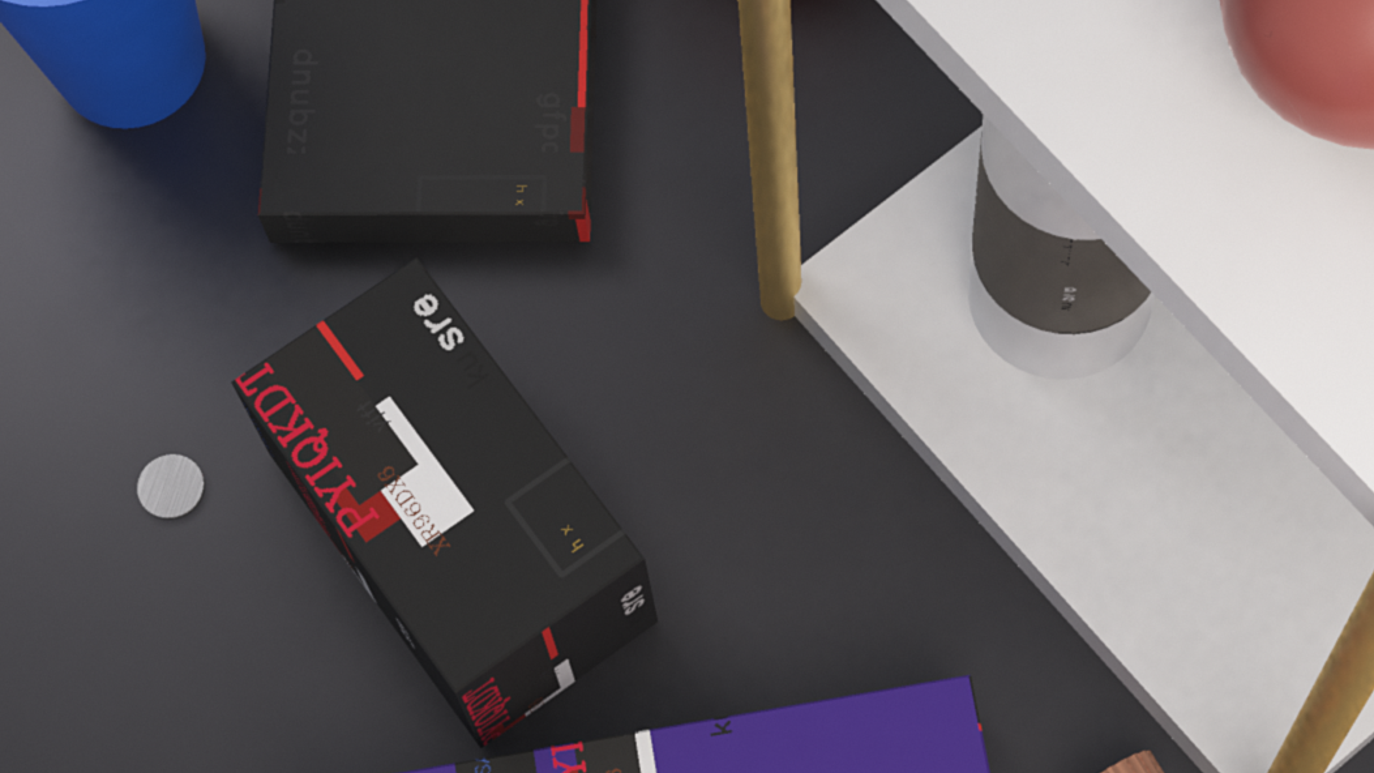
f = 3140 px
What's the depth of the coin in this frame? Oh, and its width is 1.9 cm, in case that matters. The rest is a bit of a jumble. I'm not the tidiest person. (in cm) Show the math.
Physical size ≈ 1.9 cm, as given
Opposite edges: (137, 487), (204, 487)
Apparent size = 204 - 137 = 67 px
Depth = focal length * physical size / apparent size = 3140 * 1.9 / 67 = 89.0 cm
